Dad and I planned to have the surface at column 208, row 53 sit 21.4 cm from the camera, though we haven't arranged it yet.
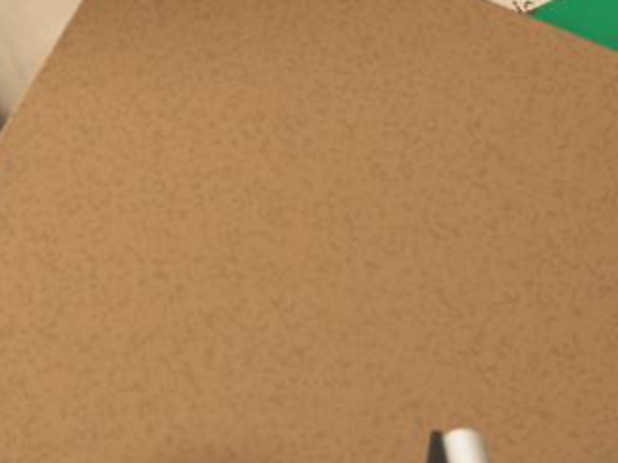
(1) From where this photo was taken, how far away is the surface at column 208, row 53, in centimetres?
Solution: Approx. 16.9 cm
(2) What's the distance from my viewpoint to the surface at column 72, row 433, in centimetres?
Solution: Approx. 14.2 cm
